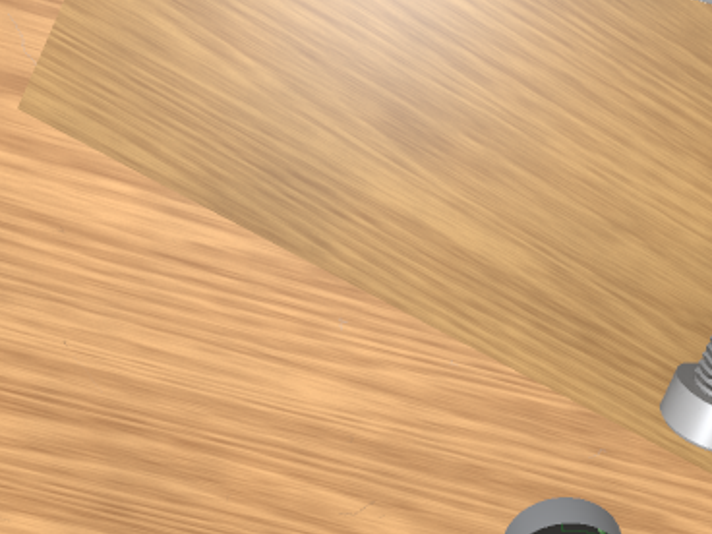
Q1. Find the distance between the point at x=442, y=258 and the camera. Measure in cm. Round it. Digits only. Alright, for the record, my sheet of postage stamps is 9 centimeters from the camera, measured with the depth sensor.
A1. 31

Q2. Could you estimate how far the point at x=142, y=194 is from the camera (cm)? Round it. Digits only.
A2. 31

